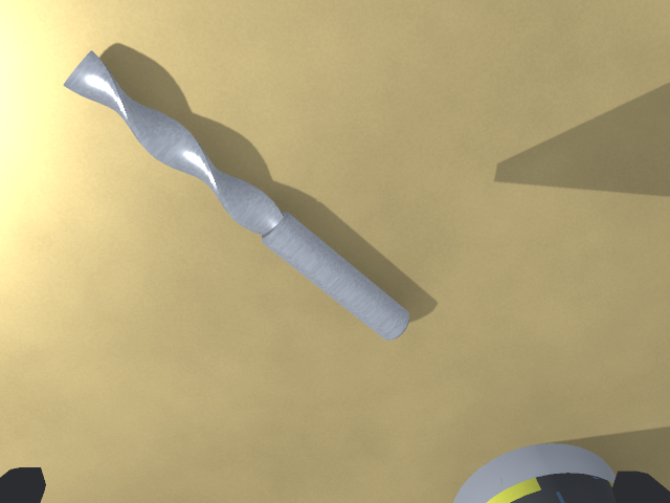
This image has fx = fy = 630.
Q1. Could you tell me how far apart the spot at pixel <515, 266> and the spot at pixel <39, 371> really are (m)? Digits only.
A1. 0.161

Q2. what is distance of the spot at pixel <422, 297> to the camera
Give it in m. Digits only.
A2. 0.206

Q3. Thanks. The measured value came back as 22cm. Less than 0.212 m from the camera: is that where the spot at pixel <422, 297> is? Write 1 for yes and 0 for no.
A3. 0

